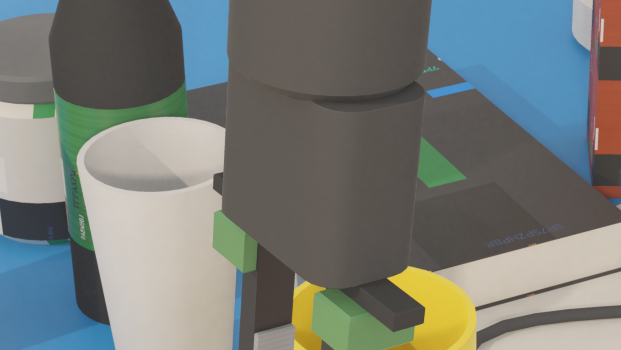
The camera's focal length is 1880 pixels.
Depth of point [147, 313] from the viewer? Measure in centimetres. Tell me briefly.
About 80.2 centimeters from the camera.
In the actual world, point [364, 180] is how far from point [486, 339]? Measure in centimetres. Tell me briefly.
Close to 35.9 centimeters.
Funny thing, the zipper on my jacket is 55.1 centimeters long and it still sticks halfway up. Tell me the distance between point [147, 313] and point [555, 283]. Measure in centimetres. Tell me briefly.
roughly 21.5 centimeters
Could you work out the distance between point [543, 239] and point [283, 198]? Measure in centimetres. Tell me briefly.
Roughly 37.4 centimeters in a straight line.
